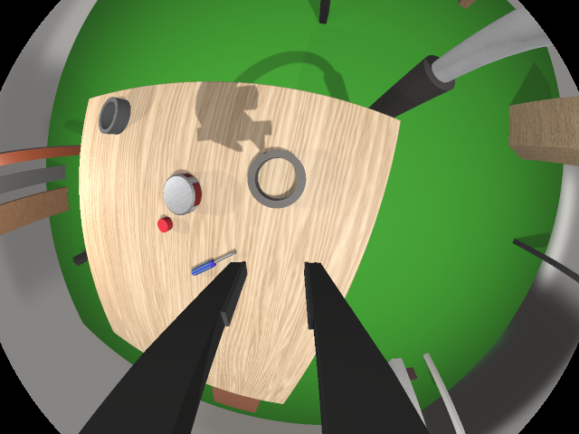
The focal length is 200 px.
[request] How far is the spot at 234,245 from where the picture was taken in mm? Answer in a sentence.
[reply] I'd say 400 mm.
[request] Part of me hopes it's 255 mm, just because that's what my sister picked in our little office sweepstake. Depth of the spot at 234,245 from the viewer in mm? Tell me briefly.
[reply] About 400 mm.
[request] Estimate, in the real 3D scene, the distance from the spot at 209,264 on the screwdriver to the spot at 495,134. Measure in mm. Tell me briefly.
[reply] Somewhere around 2337 mm.
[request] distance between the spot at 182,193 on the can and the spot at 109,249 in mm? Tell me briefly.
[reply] approx 436 mm
